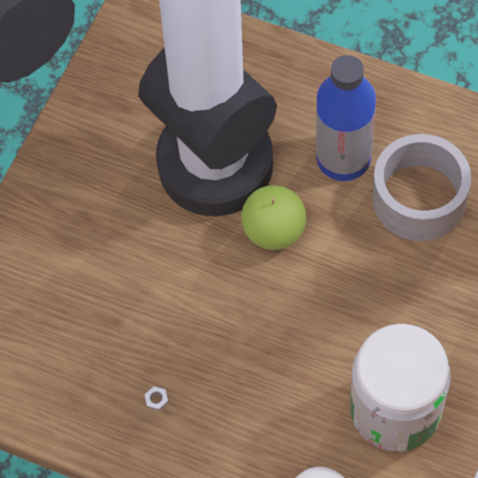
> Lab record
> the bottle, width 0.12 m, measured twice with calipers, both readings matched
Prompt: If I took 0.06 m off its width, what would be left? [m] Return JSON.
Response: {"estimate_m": 0.06}

